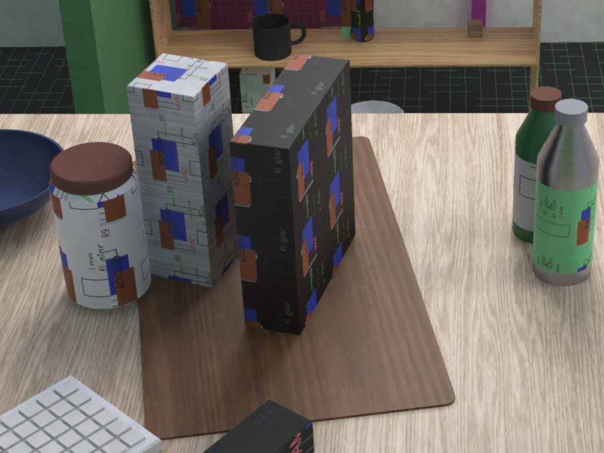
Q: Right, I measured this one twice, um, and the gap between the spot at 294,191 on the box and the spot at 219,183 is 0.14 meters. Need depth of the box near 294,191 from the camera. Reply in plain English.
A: 1.29 meters from the camera.
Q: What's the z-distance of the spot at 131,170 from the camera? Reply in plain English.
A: 1.36 meters from the camera.
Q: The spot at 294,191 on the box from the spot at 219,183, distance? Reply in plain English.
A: Straight line: 0.14 meters.
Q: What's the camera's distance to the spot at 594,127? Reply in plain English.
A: The camera is 1.67 meters from the spot at 594,127.
